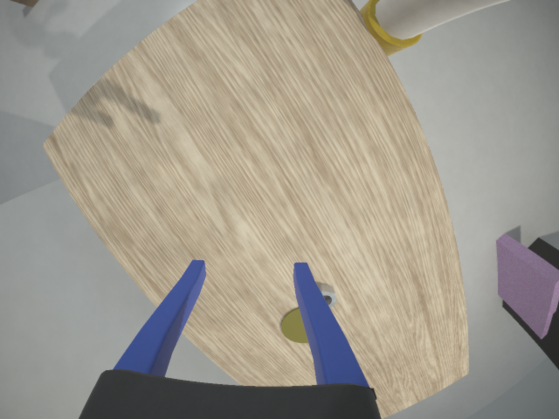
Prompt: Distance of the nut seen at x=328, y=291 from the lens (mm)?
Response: 407 mm

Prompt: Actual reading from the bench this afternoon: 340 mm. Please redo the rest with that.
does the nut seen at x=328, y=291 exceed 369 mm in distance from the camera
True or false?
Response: False

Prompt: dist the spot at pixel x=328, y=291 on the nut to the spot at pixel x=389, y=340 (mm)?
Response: 190 mm

